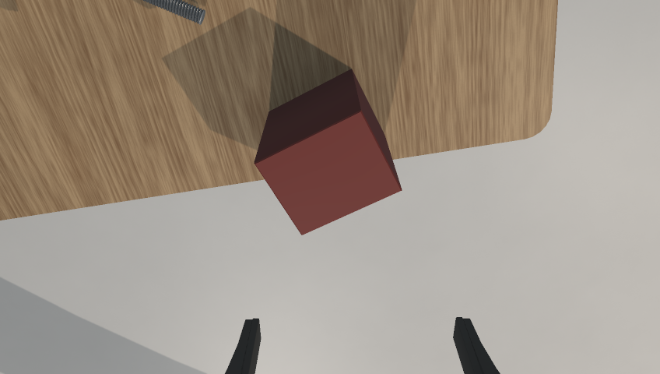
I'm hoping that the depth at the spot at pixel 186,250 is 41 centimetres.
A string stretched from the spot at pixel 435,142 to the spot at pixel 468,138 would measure 2 centimetres.
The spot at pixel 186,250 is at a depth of 32 centimetres.
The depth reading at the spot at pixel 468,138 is 28 centimetres.
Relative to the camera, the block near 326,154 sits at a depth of 21 centimetres.
